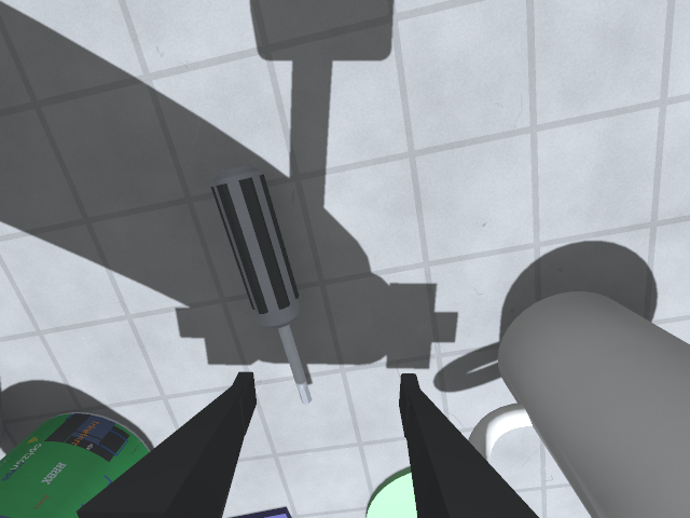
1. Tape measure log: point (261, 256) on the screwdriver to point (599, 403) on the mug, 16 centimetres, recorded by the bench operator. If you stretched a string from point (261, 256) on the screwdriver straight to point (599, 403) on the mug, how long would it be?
16 centimetres.
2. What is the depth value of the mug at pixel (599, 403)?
13.4 centimetres.
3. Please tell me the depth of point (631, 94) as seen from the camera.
16.5 centimetres.
